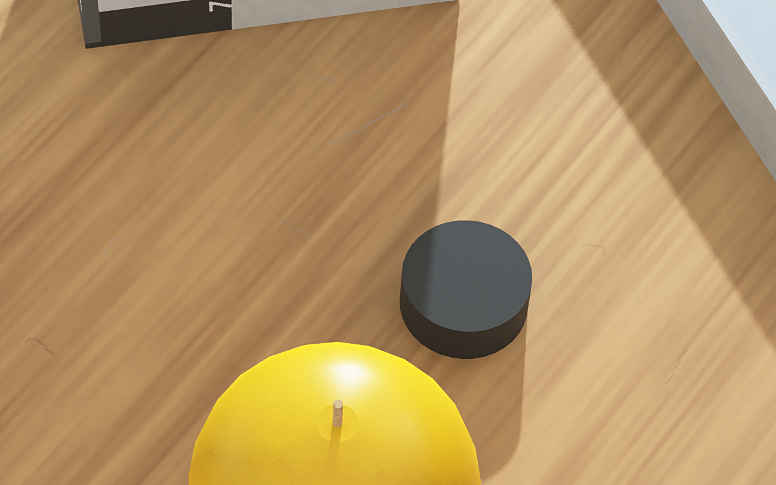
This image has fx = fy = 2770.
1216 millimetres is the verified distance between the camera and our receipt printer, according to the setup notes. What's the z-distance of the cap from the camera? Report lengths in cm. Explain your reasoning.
Real size ≈ 3.7 cm
Edge pixels: (401, 280), (529, 298)
Apparent size = sqrt((529 - 401)^2 + (298 - 280)^2) = 129 px
Depth = focal length * real size / apparent size = 2770 * 3.7 / 129 = 79.4 cm
